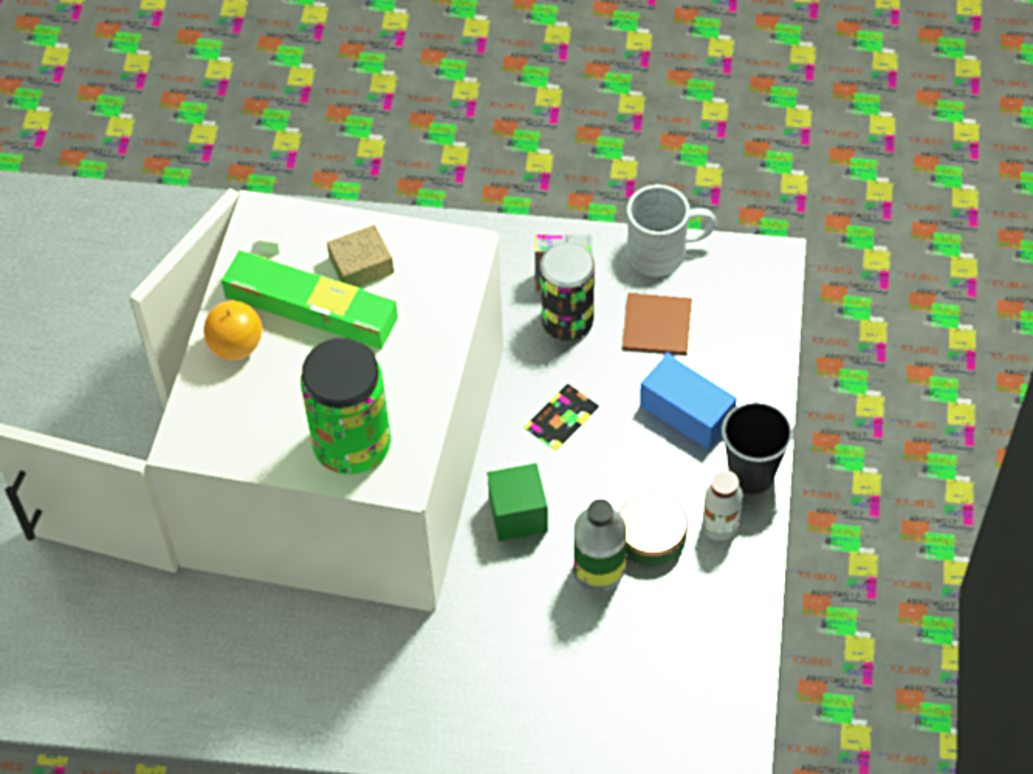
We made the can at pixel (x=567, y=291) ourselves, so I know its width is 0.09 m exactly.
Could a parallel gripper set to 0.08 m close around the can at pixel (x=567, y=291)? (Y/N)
N
